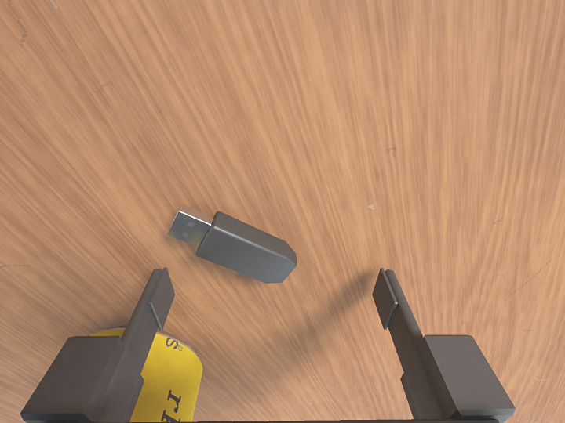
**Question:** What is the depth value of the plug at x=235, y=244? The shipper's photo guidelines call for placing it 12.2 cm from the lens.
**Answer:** Around 9.9 cm.

